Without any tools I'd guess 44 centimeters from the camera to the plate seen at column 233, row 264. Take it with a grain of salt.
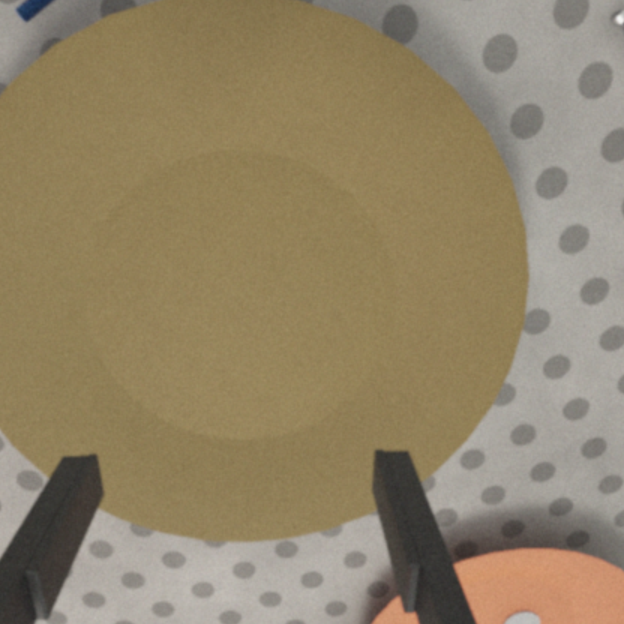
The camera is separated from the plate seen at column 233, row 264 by 23 centimeters.
